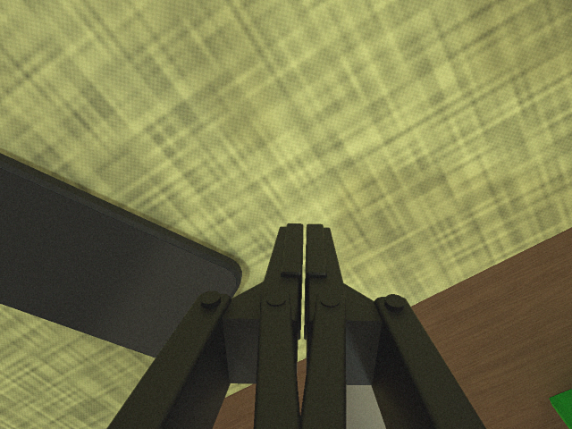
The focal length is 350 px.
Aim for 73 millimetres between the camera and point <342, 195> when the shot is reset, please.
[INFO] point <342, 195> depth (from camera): 158 millimetres
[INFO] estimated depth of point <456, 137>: 145 millimetres
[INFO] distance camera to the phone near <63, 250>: 163 millimetres
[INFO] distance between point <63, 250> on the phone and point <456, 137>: 179 millimetres
